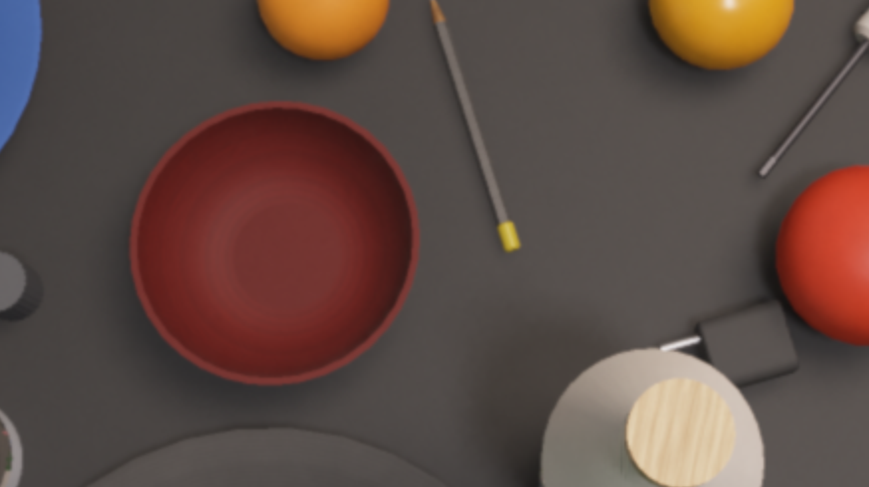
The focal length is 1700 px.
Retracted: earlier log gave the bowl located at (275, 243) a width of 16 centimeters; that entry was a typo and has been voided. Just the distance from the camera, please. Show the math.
Real size ~ 12.6 cm
Edges: (172, 345), (377, 140)
Apparent size = sqrt((377 - 172)**2 + (345 - 140)**2) = 290 px
Distance = focal length * real size / apparent size = 1700 * 12.6 / 290 = 73.9 cm
